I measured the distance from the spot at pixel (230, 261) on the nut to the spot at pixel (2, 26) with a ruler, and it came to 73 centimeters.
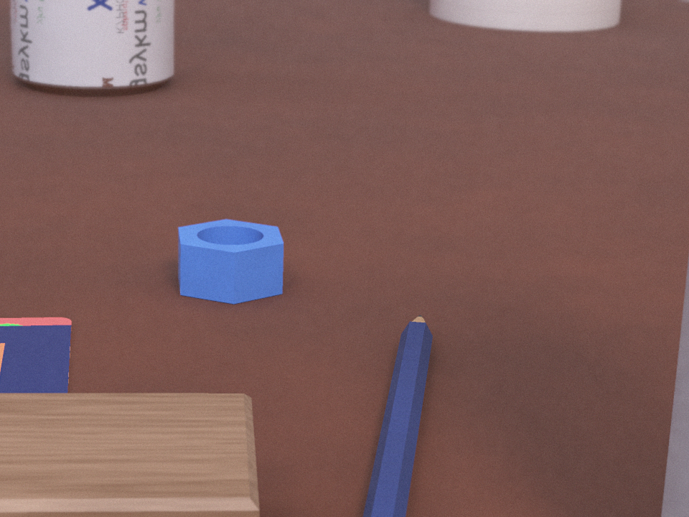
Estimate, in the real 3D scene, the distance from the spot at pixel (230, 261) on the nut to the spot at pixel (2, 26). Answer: The answer is 73 centimeters.
